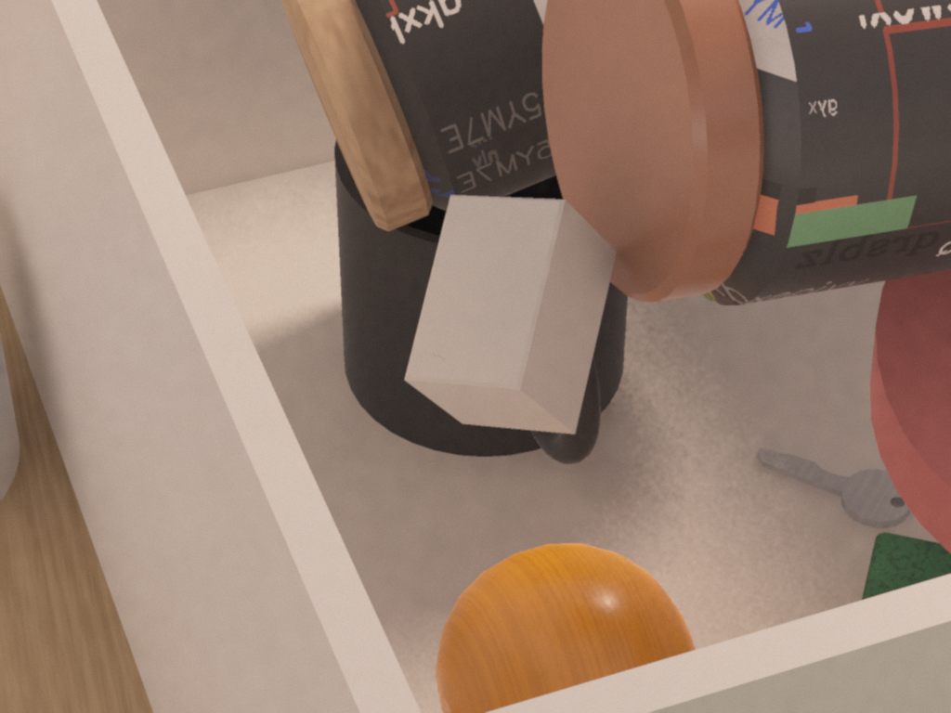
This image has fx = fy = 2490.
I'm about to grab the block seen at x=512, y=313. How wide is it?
Probably around 0.036 m.
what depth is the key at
0.689 m or so.
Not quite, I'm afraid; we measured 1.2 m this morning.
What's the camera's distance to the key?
Depth: 1.2 m.
